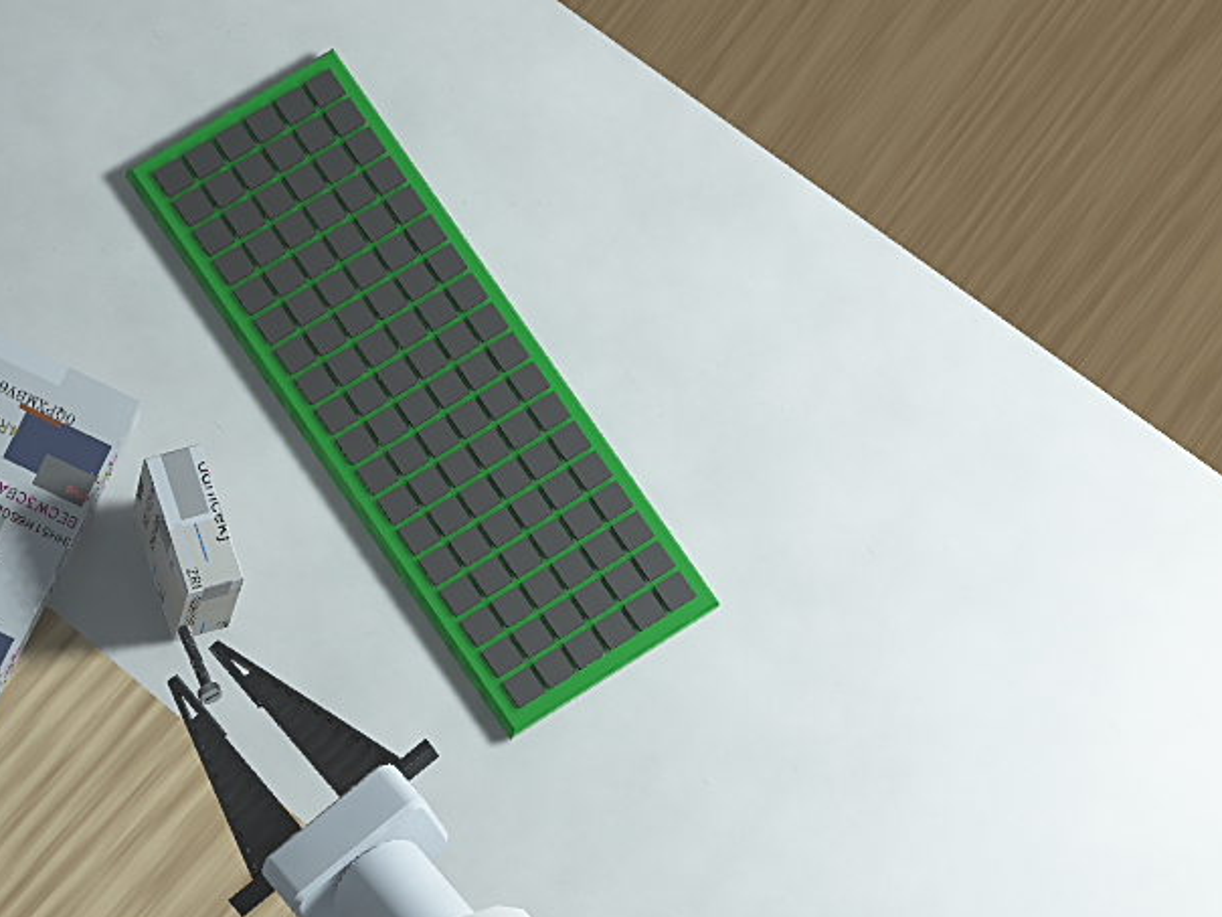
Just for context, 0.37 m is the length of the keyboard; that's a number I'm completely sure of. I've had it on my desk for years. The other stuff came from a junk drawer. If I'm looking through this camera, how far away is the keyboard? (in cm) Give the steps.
True span ≈ 37.0 cm, as given
Edge pixels: (231, 110), (614, 670)
Span in pixels = √((614 - 231)² + (670 - 110)²) = 678 px
Focal length ≈ 4040 px
Depth = focal length · true span / span in pixels = 4040 · 37.0 / 678 = 220.5 cm
